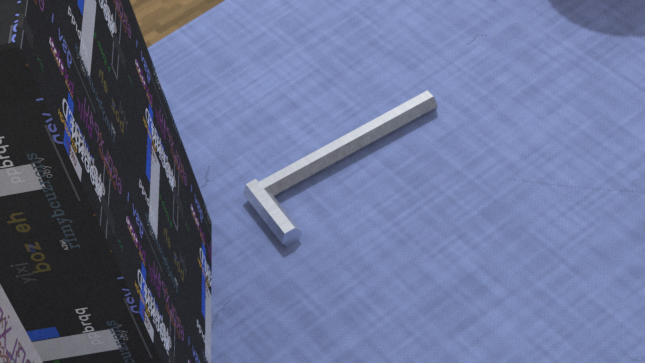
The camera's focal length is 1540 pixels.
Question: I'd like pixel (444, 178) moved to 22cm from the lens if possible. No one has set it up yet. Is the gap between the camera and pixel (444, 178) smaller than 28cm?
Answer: No

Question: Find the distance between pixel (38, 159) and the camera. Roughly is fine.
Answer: It's 32cm away.

